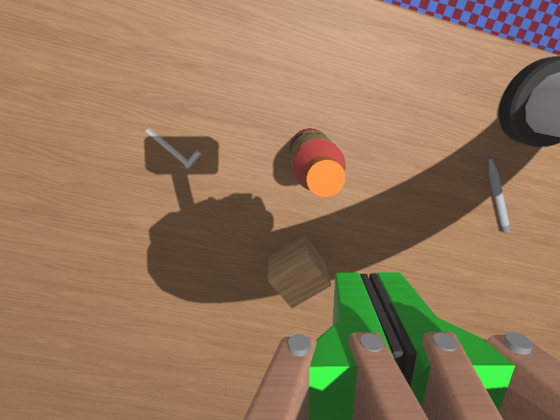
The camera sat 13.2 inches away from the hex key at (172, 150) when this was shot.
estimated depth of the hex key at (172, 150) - 13.2 inches.
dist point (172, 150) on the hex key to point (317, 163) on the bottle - 7.2 inches.
